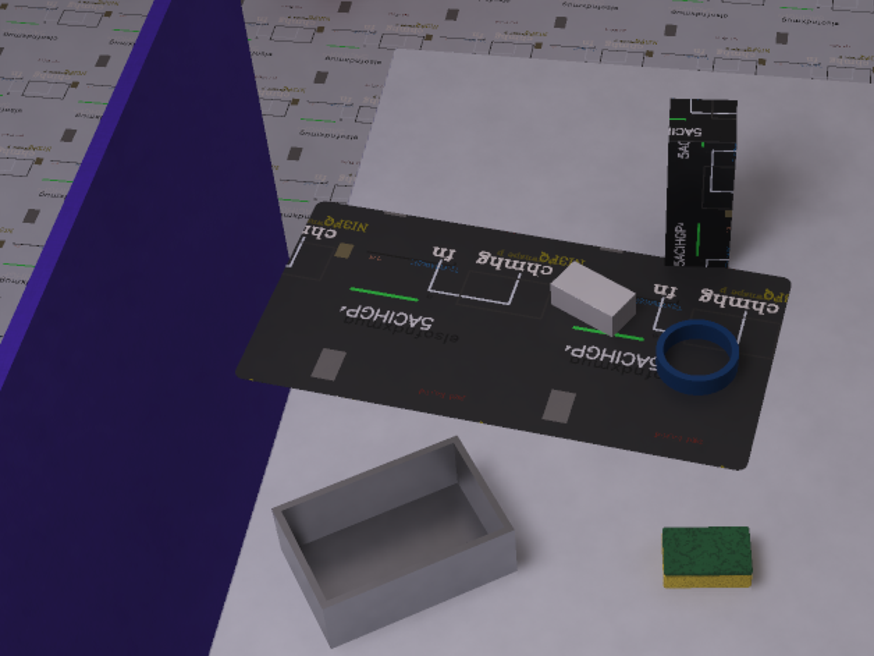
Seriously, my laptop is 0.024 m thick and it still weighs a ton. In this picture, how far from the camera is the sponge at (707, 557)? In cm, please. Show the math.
Real size: about 8.8 cm
Edge pixels: (663, 557), (750, 557)
Size in pixels = 750 - 663 = 87 px
Focal length: about 1860 px
Depth = focal length * real size / size in pixels = 1860 * 8.8 / 87 = 188.1 cm
